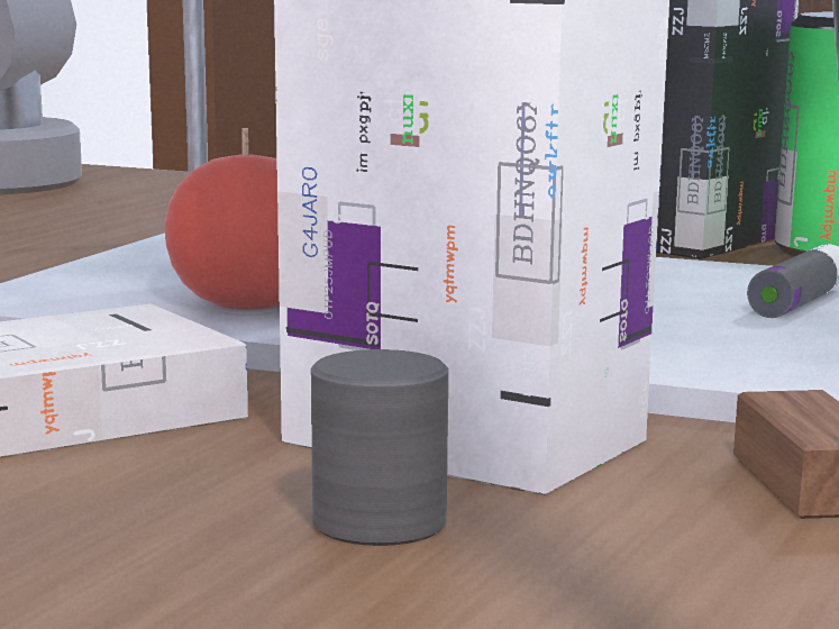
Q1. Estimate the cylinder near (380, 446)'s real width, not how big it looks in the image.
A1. 3.4 cm.

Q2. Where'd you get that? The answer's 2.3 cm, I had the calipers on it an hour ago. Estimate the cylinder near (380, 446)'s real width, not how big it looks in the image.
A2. 2.3 cm.

